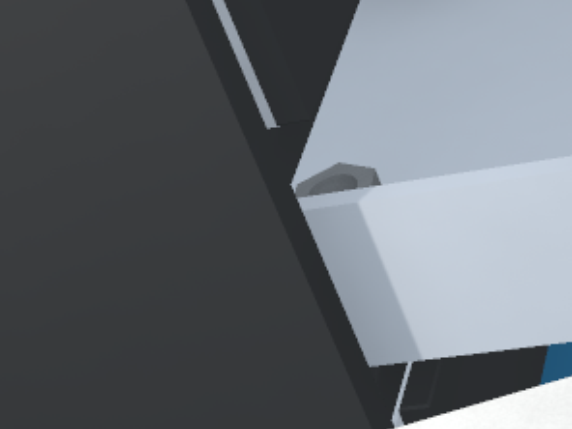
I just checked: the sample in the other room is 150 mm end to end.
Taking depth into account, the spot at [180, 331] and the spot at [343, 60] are 238 mm apart.
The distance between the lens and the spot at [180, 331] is 833 mm.
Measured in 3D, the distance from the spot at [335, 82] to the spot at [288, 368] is 222 mm.
